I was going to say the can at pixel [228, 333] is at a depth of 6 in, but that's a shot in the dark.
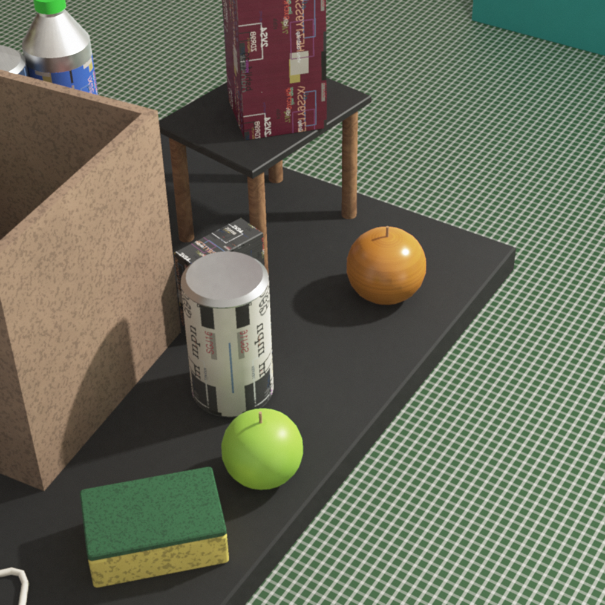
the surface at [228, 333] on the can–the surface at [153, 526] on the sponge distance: 6 in
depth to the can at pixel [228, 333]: 36 in
